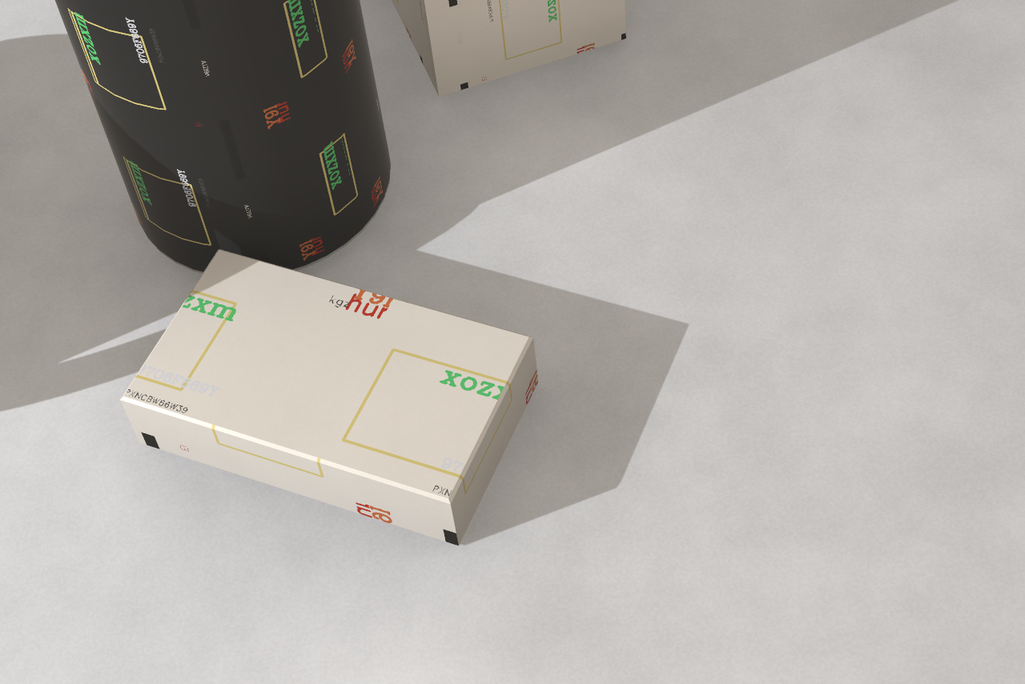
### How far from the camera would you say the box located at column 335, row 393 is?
around 41.8cm

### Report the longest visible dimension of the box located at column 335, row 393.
around 9.3cm

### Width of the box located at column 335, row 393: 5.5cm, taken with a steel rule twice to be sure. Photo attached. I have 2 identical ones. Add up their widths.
11cm

